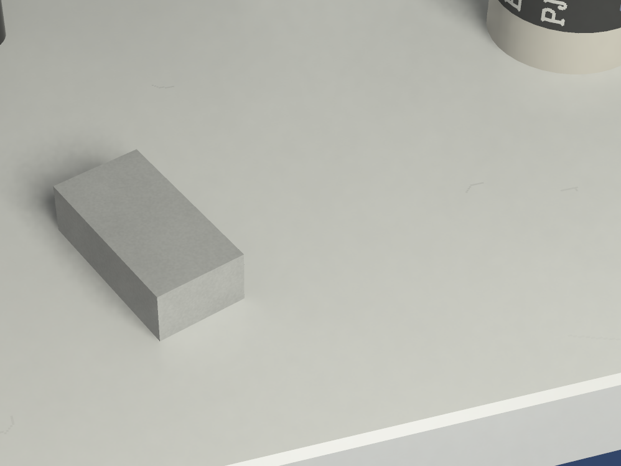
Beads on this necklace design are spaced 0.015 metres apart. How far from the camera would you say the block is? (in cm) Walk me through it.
Actual size: about 2.9 cm
Edges: (106, 281), (191, 203)
Size in pixels = sqrt((191 - 106)^2 + (281 - 203)^2) = 115 px
Focal length: about 1570 px
Depth = focal length * actual size / size in pixels = 1570 * 2.9 / 115 = 39.6 cm
